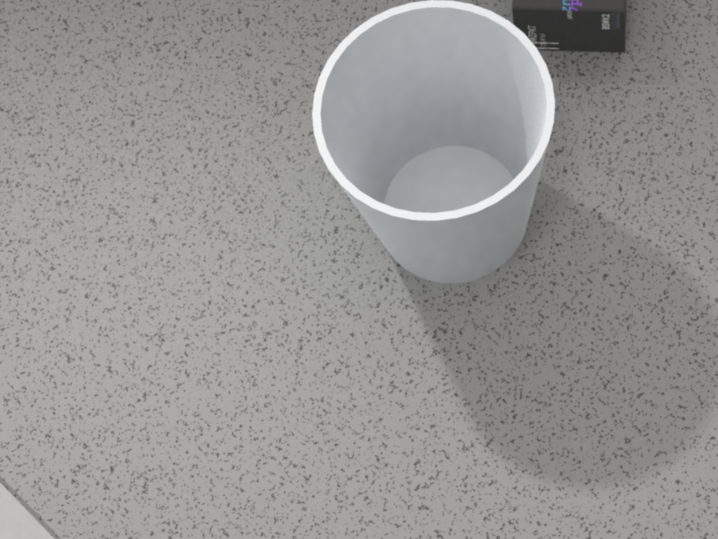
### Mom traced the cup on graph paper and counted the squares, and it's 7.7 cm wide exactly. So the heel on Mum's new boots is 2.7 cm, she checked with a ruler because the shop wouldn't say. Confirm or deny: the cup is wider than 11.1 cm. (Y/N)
N

